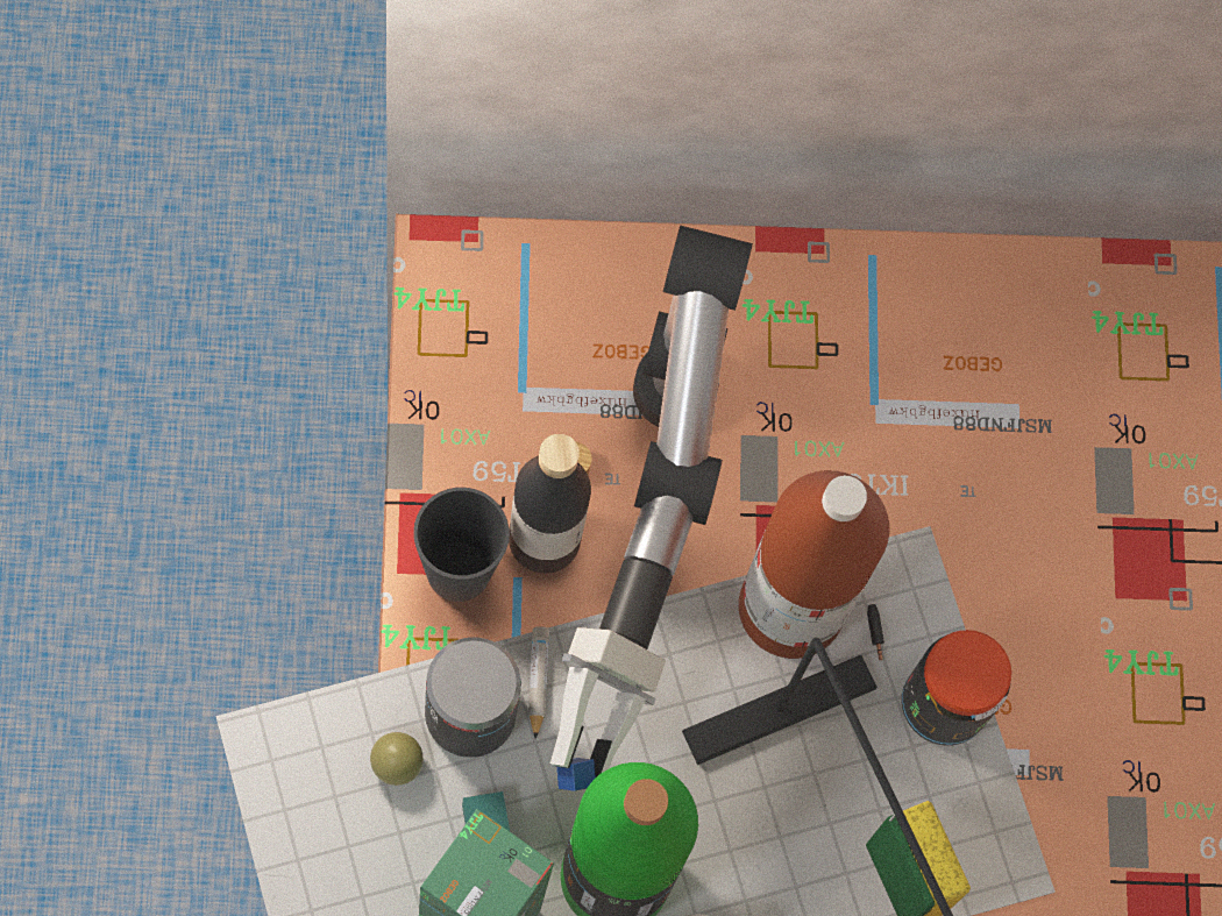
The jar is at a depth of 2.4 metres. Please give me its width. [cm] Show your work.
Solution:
Depth ≈ 240.0 cm (your figure)
Edge pixels: (920, 662), (994, 713)
Span in pixels = √((994 - 920)² + (713 - 662)²) = 90 px
Focal length ≈ 3020 px
Real span = depth · span in pixels / focal length = 240.0 · 90 / 3020 = 7.2 cm
